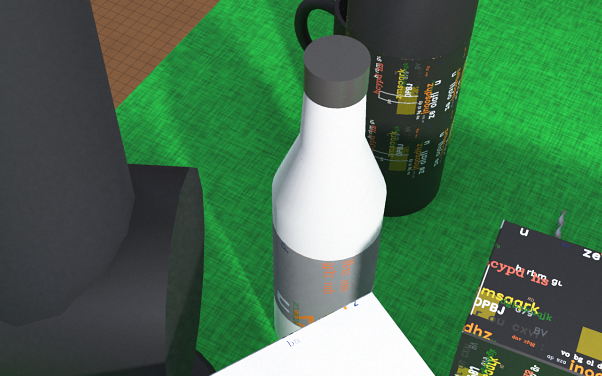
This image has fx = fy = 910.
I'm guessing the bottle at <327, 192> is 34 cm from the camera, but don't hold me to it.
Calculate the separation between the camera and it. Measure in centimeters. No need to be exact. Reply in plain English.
The scene depth at the bottle at <327, 192> is 45 cm.
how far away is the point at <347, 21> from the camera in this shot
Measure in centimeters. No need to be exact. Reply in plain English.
The point at <347, 21> has a depth from the camera of 54 cm.
